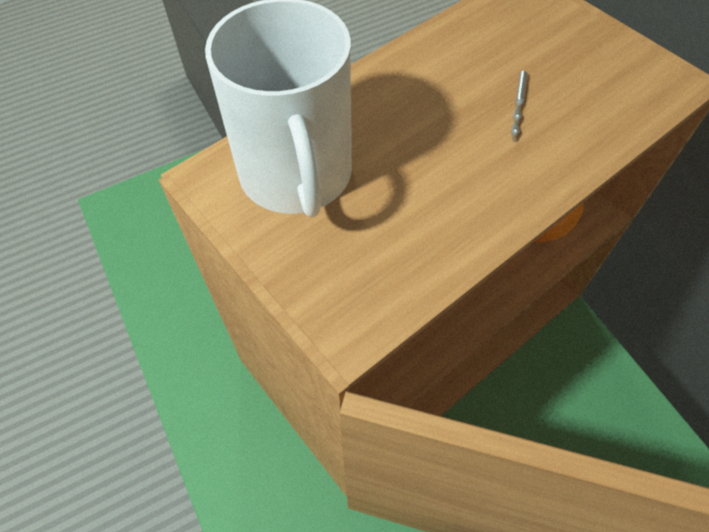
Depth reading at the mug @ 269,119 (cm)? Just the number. 34.4
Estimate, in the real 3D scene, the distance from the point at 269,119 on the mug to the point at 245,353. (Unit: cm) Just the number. 36.2
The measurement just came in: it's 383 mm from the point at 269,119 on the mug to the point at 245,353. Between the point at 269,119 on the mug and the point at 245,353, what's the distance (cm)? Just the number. 38.3
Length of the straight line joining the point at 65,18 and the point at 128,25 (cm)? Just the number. 27.2
